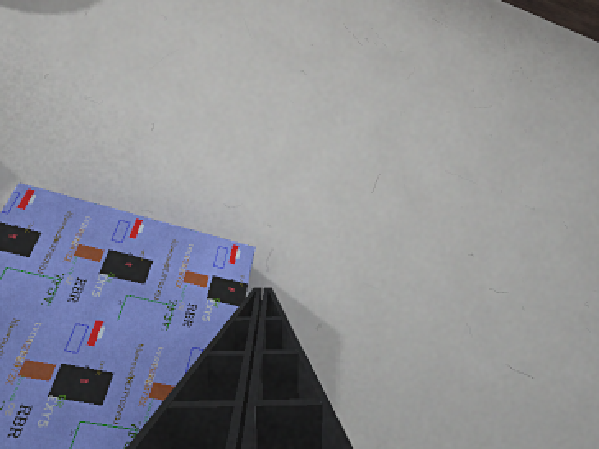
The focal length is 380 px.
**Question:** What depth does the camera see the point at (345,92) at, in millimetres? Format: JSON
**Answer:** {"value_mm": 330}

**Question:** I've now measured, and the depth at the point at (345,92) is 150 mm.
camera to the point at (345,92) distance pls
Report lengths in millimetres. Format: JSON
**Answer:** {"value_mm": 150}

